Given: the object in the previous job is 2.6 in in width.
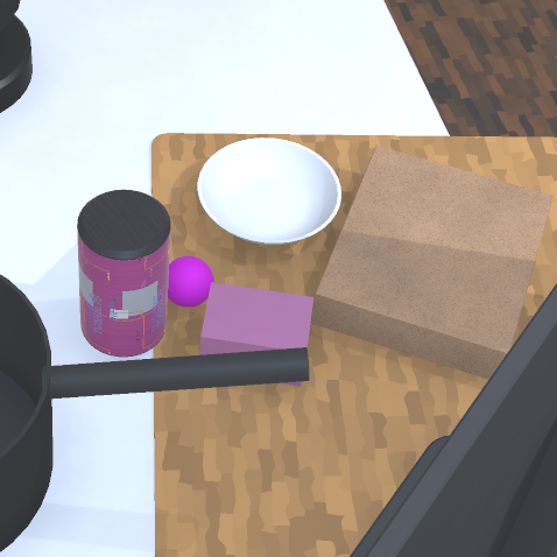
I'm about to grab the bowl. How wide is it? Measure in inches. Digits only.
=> 4.6
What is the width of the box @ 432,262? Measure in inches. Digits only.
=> 5.9
